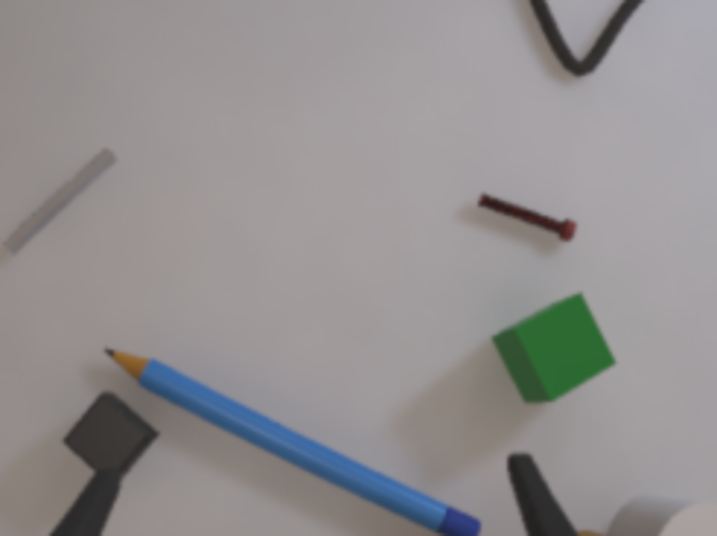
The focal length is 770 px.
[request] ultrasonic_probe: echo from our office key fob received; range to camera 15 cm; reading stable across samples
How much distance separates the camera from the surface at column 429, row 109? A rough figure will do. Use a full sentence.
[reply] The camera is separated from the surface at column 429, row 109 by 27 cm.
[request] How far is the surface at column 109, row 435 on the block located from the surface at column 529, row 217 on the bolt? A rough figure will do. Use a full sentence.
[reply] The vector from the surface at column 109, row 435 on the block to the surface at column 529, row 217 on the bolt has a length of 15 cm.
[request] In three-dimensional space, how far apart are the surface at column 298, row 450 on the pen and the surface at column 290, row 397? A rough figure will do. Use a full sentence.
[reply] Measured point to point, the surface at column 298, row 450 on the pen and the surface at column 290, row 397 are 2 cm apart.
